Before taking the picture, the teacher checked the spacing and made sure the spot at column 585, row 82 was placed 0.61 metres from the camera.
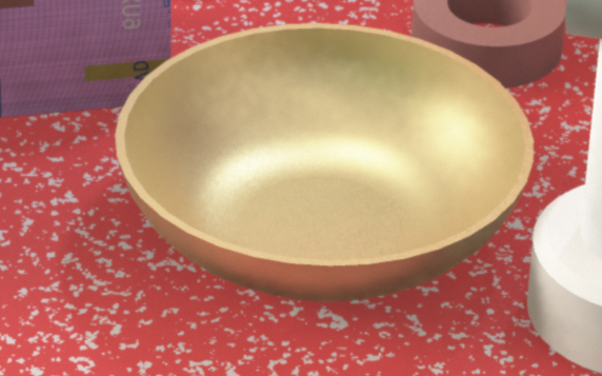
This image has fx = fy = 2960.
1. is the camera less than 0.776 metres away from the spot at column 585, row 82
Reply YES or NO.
YES
